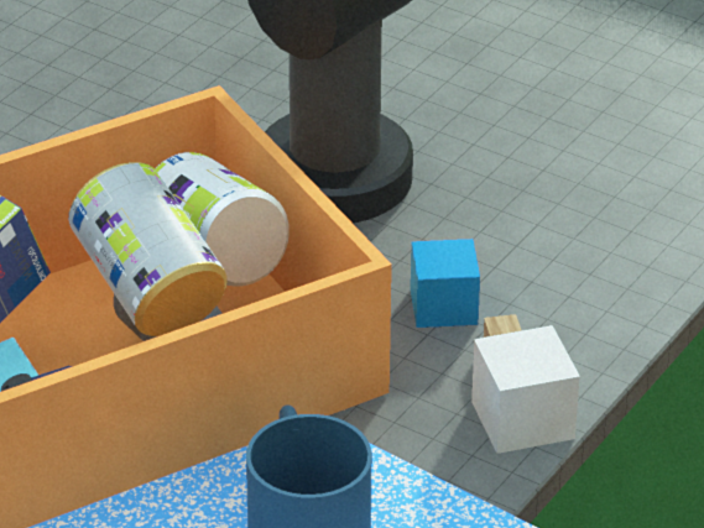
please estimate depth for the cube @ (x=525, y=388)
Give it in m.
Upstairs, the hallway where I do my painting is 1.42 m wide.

2.03 m

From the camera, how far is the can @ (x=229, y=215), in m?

2.07 m

